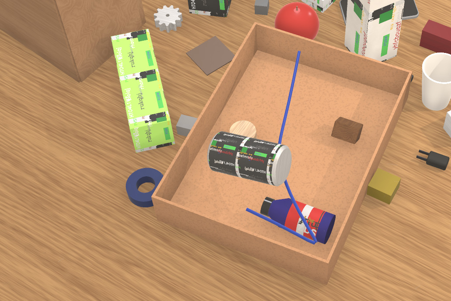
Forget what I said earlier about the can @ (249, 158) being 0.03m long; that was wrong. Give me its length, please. 0.13m
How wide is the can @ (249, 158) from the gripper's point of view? 0.06m
